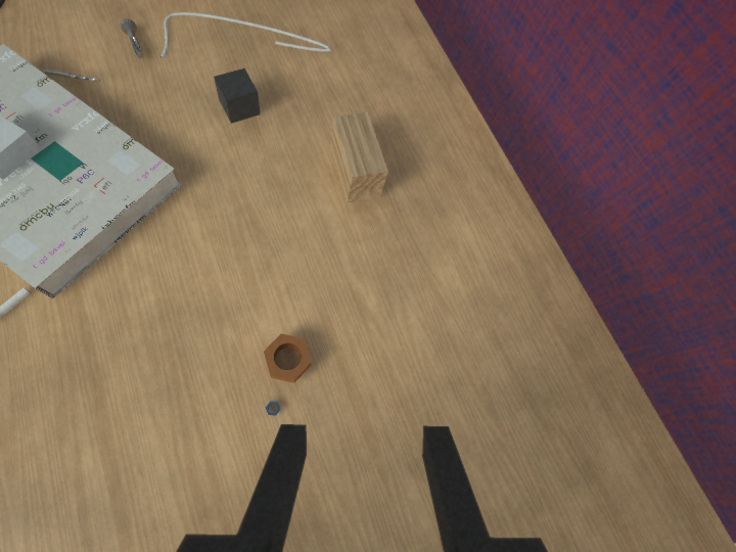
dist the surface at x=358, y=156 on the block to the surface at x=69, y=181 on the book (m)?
0.233 m
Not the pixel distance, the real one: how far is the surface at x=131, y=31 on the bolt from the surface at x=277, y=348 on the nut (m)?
0.353 m
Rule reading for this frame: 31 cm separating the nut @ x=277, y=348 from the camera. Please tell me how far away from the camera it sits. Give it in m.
0.31 m
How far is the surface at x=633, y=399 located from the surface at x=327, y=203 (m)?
0.304 m
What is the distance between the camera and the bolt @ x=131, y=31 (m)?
0.402 m
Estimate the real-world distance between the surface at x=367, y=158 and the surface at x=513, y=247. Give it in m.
0.155 m
